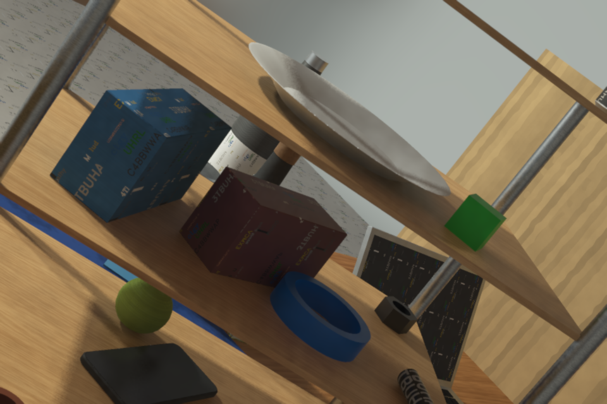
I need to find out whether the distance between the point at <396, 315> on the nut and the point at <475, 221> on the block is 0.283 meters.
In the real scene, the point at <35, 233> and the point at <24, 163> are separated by 0.289 meters, point to point.
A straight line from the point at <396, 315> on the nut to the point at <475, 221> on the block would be 0.244 meters long.
